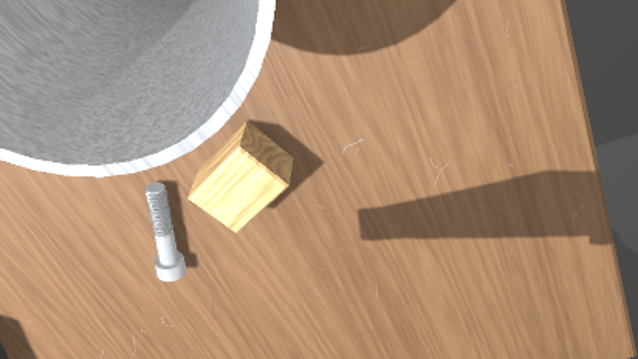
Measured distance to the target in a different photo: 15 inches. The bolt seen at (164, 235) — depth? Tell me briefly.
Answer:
10 inches.
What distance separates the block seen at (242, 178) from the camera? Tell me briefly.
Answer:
Looks like 8.8 inches.
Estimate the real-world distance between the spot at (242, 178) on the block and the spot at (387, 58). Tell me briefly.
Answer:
It's about 2.6 inches.
